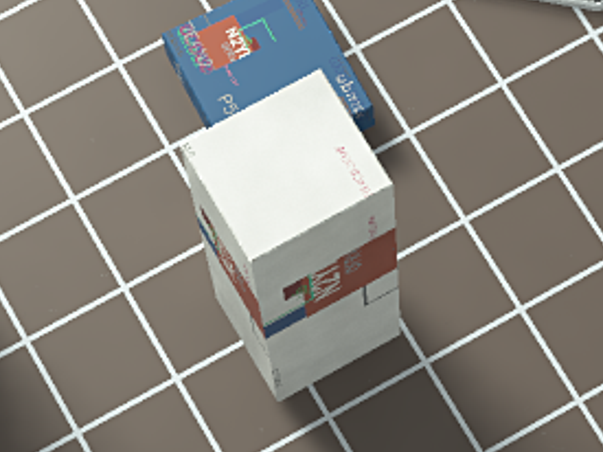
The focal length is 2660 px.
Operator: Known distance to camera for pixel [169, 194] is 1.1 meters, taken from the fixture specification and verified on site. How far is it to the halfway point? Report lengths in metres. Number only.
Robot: 0.55
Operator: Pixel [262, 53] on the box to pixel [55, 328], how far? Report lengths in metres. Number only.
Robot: 0.14
